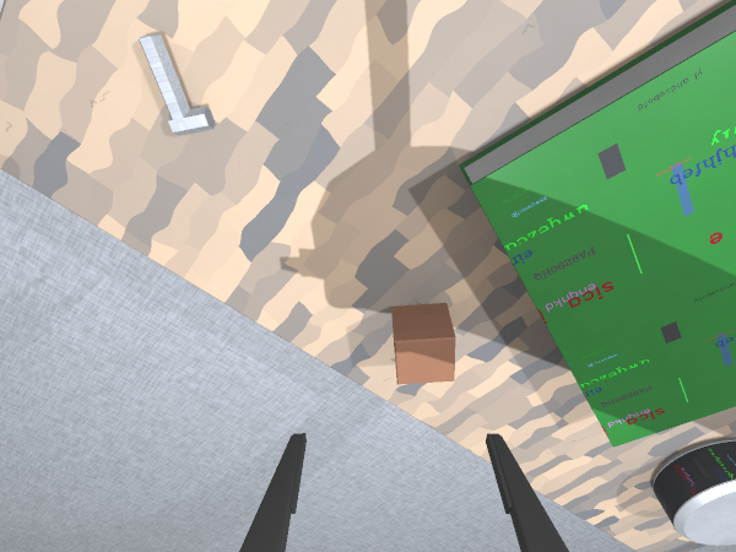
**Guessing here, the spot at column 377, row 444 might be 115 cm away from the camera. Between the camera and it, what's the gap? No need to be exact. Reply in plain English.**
Roughly 158 cm from the viewpoint.

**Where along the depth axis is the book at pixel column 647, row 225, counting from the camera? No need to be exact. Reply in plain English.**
Around 17 cm.

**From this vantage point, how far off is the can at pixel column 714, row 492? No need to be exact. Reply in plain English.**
Approximately 27 cm.

